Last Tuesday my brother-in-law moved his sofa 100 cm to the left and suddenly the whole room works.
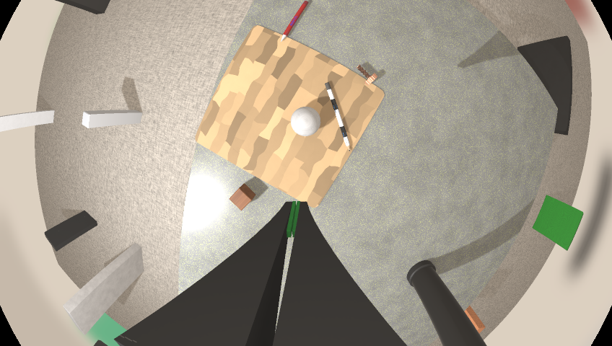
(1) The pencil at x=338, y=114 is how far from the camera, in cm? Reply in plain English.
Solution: Along the camera's viewing axis, the pencil at x=338, y=114 is 39.9 cm out.
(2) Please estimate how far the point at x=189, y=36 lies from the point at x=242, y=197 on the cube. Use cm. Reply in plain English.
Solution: A straight line from the point at x=242, y=197 on the cube to the point at x=189, y=36 would be 136.4 cm long.
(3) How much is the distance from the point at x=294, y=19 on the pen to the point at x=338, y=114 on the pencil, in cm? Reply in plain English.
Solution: The 3D distance between the point at x=294, y=19 on the pen and the point at x=338, y=114 on the pencil comes to 22.7 cm.
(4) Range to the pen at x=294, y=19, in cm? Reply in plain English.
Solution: Measured from the camera, the pen at x=294, y=19 is 35.1 cm away.
